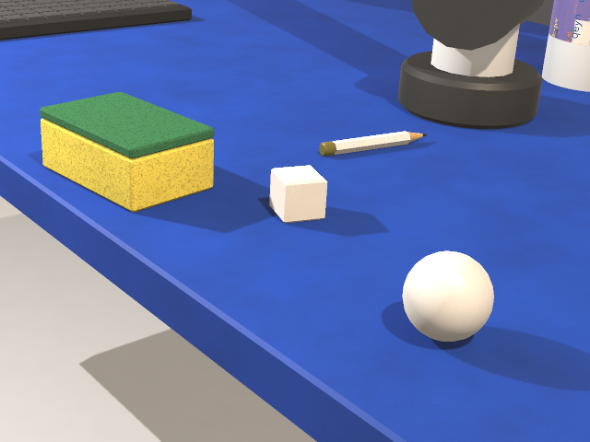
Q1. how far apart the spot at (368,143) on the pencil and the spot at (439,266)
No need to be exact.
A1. roughly 0.25m

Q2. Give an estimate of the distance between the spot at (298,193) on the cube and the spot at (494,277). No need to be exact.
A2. roughly 0.12m

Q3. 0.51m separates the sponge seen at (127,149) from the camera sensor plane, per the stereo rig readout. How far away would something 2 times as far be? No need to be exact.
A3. 1.02m

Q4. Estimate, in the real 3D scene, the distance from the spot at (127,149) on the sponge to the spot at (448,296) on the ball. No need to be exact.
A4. roughly 0.21m

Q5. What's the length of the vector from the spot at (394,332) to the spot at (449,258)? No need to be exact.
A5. roughly 0.04m

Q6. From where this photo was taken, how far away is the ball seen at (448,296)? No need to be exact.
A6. roughly 0.39m

